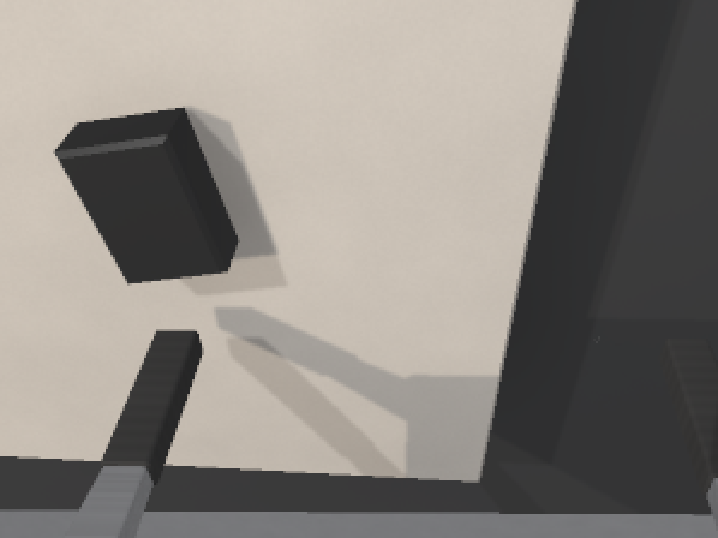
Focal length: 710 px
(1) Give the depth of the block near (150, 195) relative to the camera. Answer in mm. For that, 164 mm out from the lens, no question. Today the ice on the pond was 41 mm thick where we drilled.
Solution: 164 mm, going by the figure you gave.
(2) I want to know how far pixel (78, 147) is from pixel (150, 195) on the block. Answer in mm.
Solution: 18 mm
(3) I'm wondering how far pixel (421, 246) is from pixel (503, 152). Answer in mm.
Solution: I get 35 mm.
